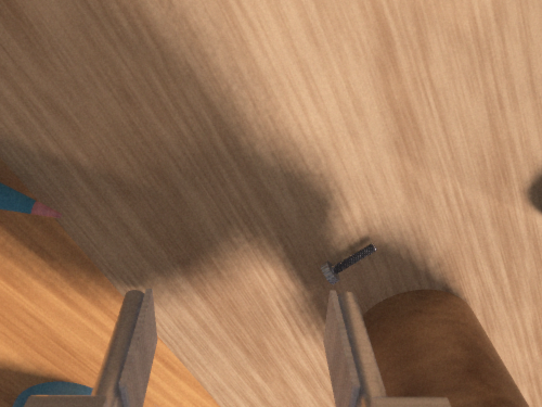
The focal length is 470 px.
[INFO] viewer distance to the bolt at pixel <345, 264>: 148 mm
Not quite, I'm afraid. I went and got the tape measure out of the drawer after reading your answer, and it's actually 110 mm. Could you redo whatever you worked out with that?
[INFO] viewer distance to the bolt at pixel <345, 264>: 110 mm
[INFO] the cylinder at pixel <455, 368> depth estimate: 100 mm
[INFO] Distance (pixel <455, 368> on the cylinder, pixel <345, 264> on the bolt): 31 mm
